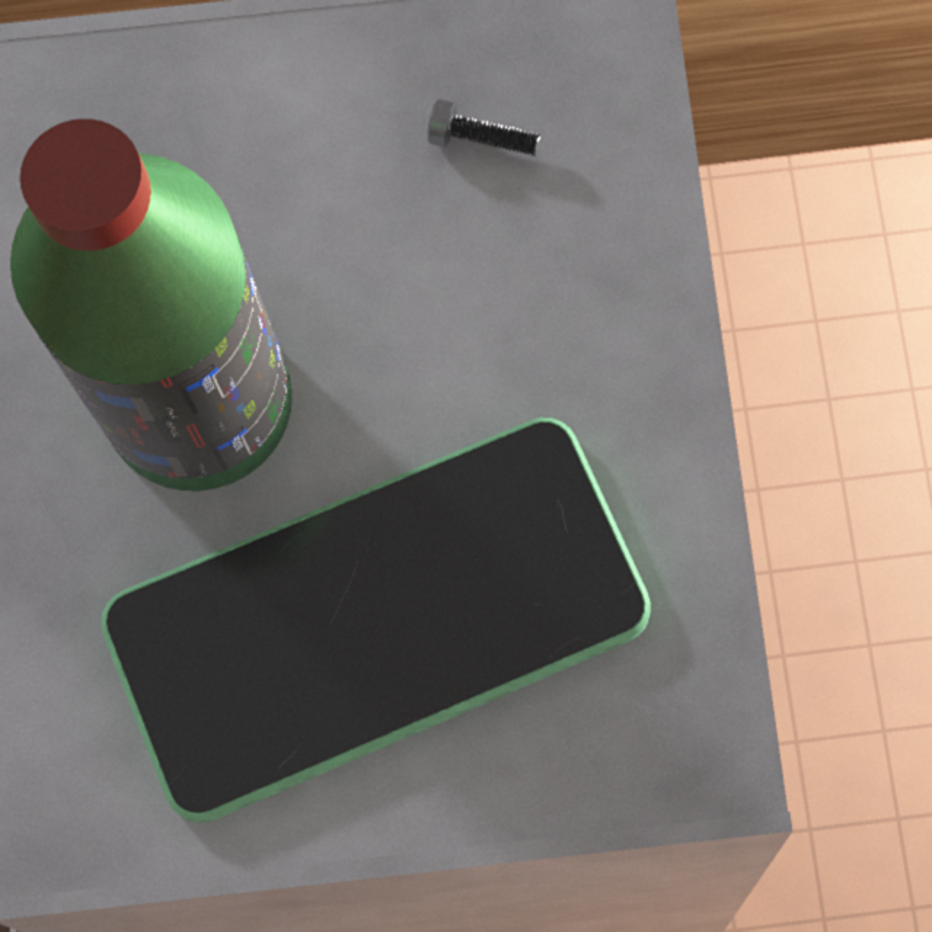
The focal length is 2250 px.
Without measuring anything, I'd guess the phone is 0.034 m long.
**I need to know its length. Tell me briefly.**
Roughly 0.158 m.

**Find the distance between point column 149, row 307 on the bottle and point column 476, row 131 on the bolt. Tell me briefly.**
Roughly 0.184 m in a straight line.

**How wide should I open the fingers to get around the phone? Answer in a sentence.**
It's about 0.077 m across.

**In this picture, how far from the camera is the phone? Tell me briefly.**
Estimated at 0.691 m.

